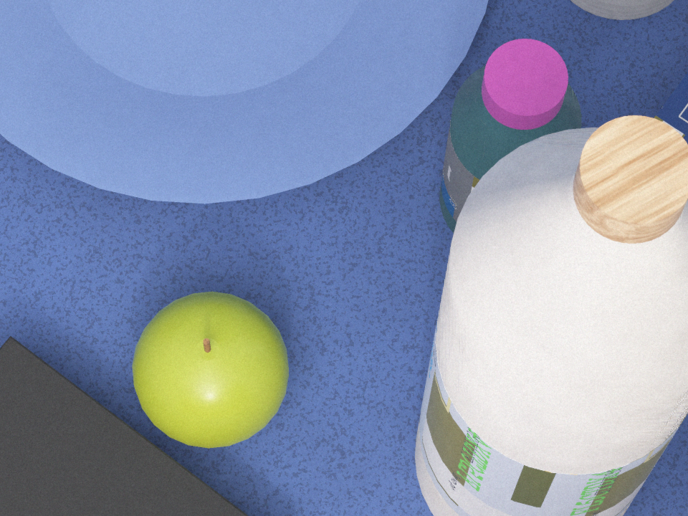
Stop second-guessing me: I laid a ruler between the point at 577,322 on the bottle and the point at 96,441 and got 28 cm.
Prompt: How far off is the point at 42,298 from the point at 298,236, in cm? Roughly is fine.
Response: 11

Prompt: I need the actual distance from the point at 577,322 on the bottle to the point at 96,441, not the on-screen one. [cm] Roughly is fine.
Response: 28

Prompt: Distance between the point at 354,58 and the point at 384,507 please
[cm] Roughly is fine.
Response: 19

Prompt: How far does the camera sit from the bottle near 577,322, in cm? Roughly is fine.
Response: 60

